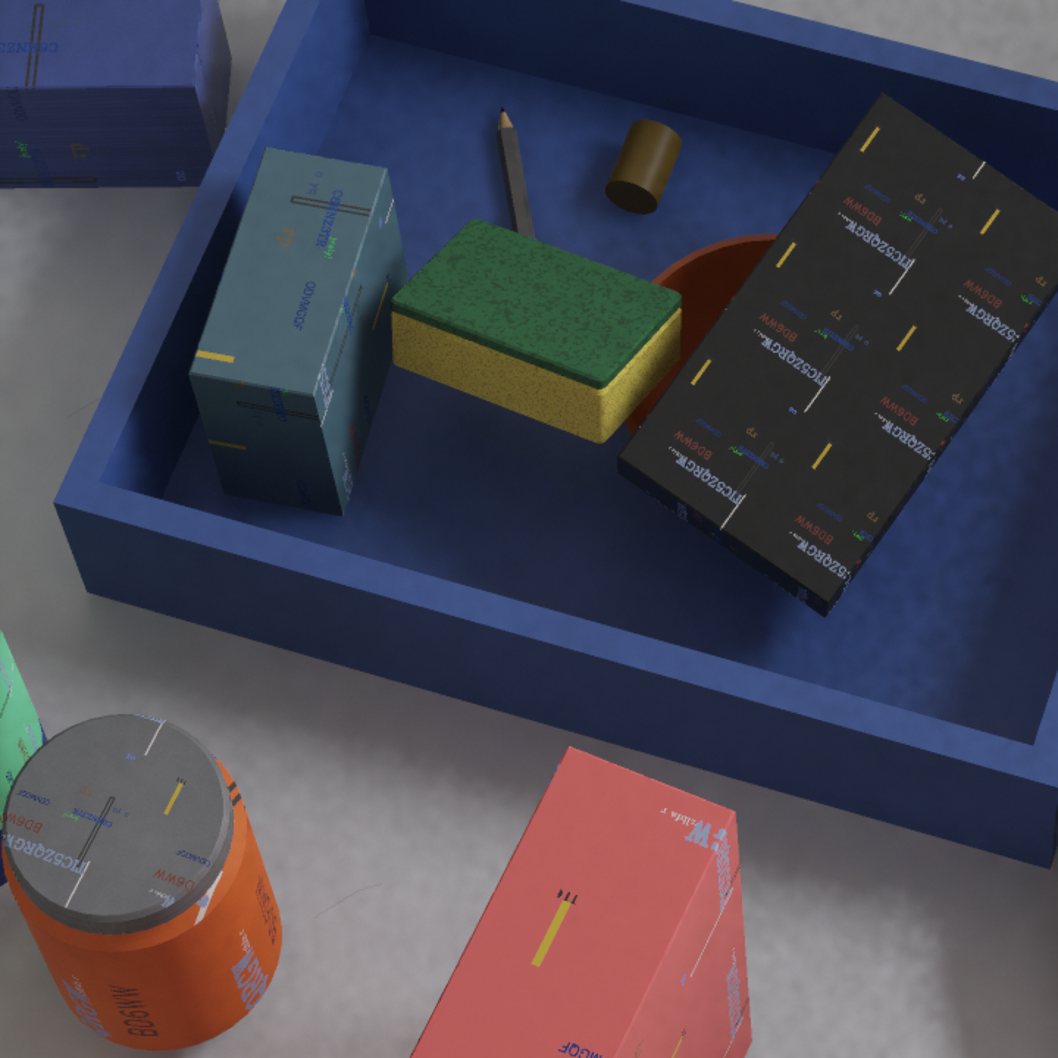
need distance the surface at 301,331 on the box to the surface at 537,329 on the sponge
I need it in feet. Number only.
0.3
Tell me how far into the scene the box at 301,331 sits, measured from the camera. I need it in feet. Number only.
5
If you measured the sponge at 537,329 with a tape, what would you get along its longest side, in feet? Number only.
0.3
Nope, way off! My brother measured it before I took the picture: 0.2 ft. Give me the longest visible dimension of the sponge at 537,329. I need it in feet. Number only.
0.2
